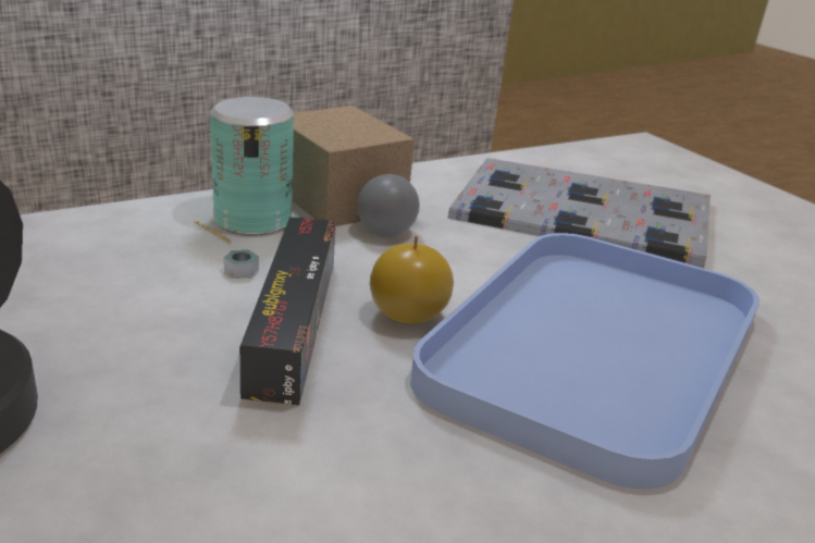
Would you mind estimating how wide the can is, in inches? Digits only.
2.8

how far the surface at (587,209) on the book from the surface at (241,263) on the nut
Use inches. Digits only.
14

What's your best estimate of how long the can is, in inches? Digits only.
4.9

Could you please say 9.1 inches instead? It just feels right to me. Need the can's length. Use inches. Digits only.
4.9

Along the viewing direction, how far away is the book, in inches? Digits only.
31.6

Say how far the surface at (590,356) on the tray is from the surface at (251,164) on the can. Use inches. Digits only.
12.7

